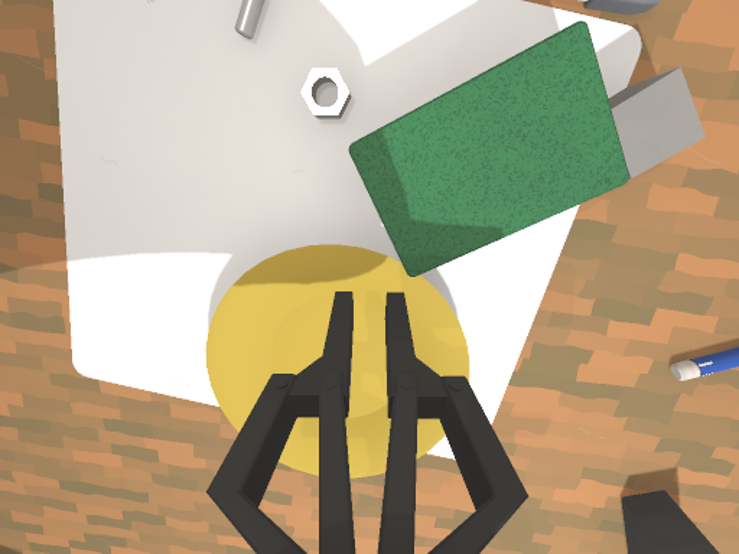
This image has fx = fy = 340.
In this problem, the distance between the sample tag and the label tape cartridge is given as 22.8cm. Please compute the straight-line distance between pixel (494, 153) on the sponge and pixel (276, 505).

Roughly 26.8cm in a straight line.

